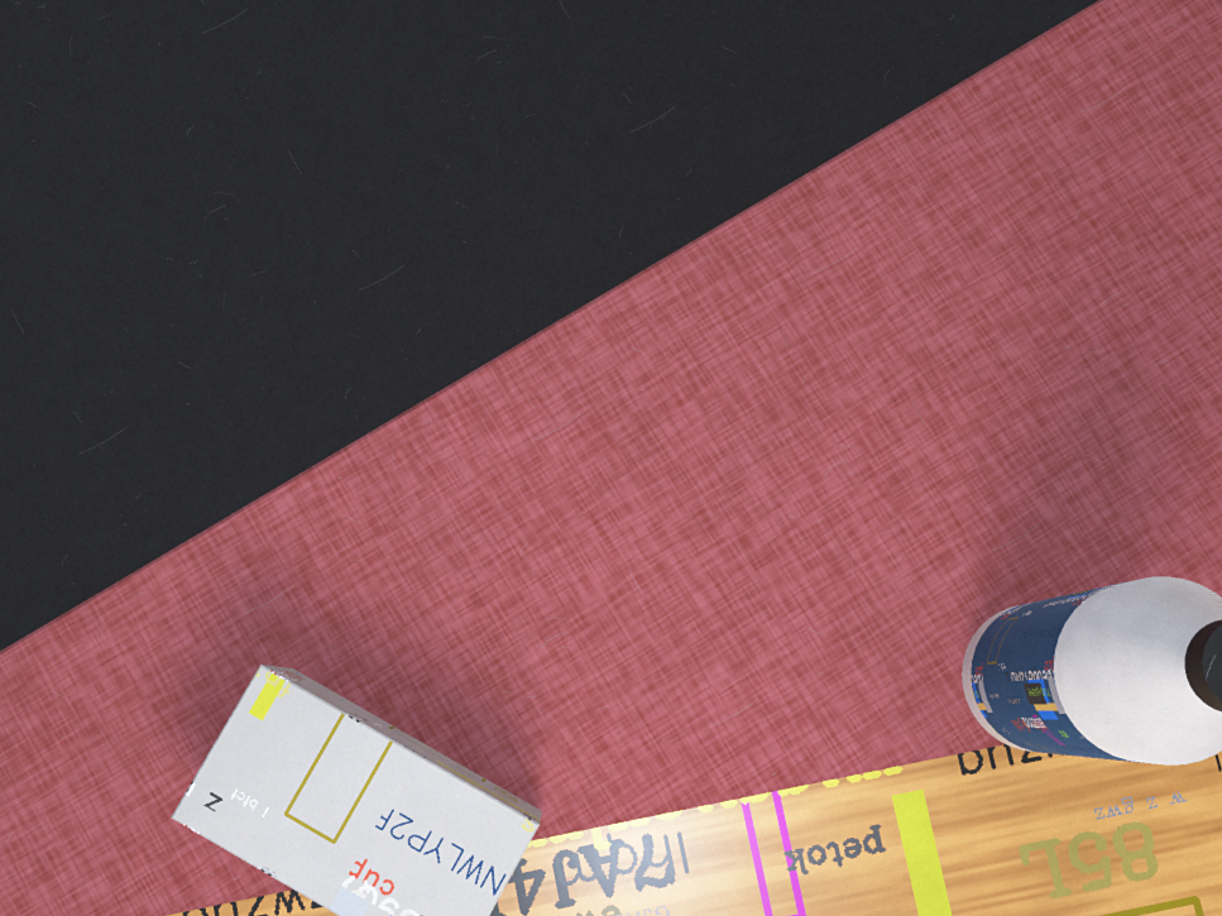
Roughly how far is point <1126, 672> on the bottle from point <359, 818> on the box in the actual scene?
29 centimetres
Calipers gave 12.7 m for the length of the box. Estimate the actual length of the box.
About 12.7 centimetres, going by the photo. Is 12.7 m a typo?
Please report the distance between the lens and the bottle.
49.3 centimetres
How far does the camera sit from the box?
57.6 centimetres
